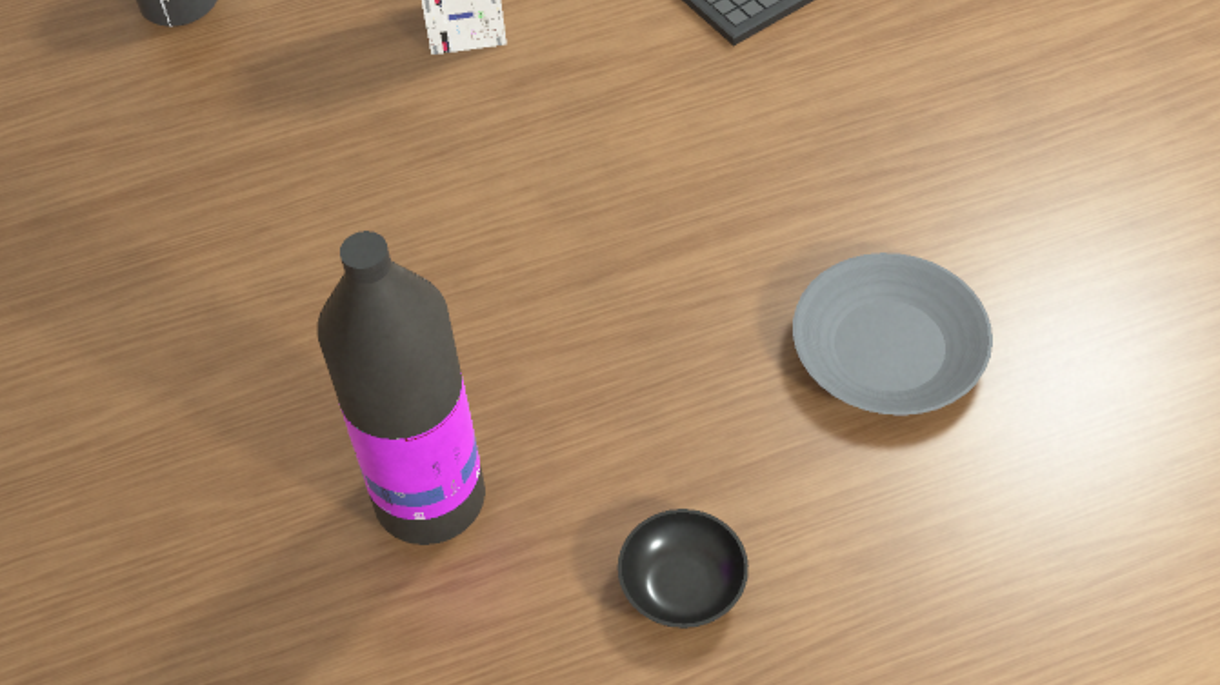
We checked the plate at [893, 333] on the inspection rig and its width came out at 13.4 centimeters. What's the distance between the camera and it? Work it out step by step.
True size = 13.4 cm, as given
Endpoints: (793, 334), (991, 334)
Apparent size = 991 - 793 = 198 px
Focal length: about 1610 px
Depth = focal length * true size / apparent size = 1610 * 13.4 / 198 = 109.0 cm
